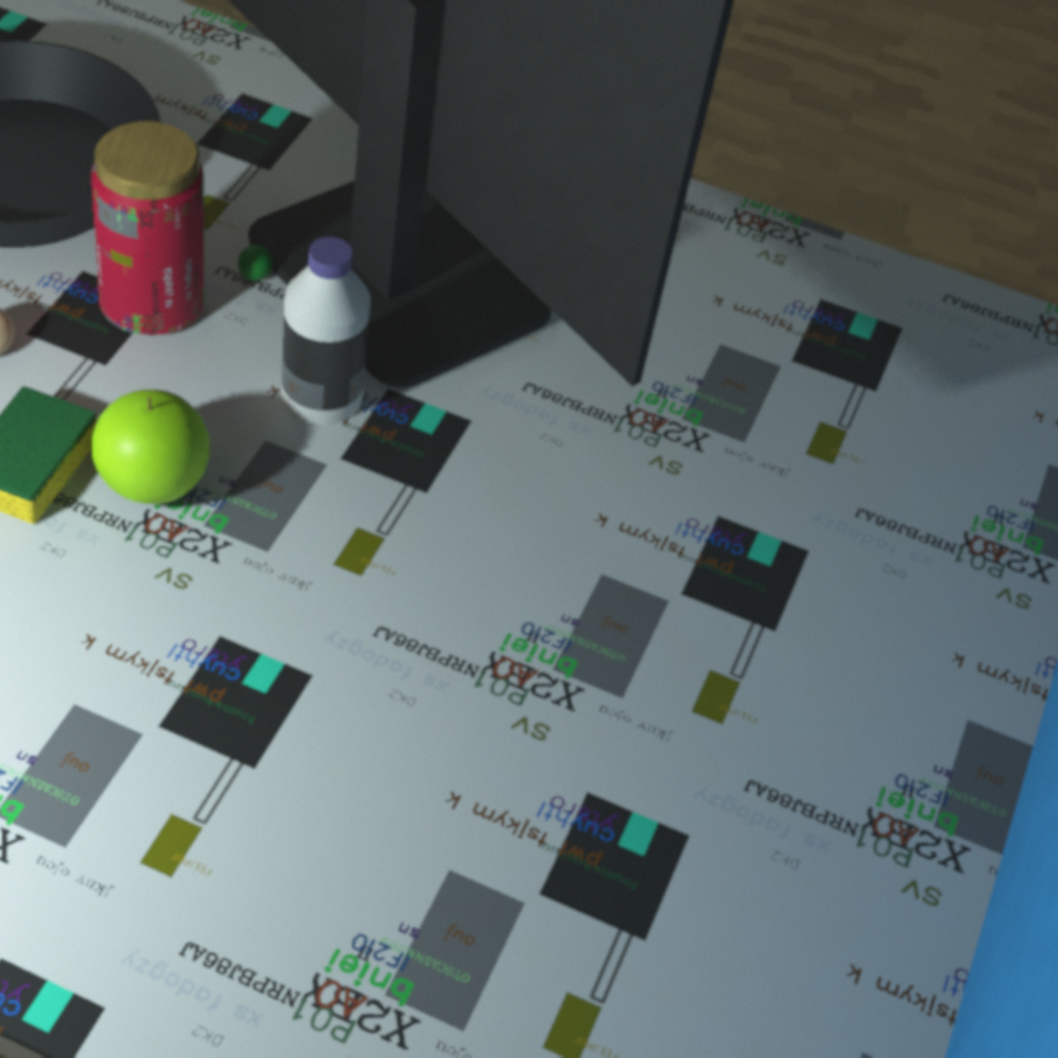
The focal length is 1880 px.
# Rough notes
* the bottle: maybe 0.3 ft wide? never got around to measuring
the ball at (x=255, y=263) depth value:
4.9 ft
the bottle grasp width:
0.2 ft
